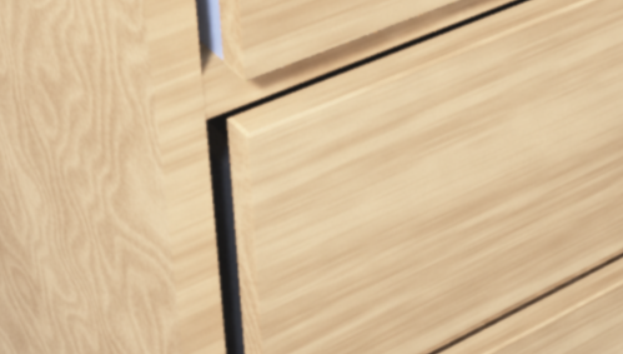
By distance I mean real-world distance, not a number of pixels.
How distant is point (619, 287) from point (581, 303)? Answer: 2.1 cm.
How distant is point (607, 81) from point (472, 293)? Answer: 9.1 cm.
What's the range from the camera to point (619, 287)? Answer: 59 cm.
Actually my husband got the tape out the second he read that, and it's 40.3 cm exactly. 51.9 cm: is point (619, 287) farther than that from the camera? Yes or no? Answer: No.
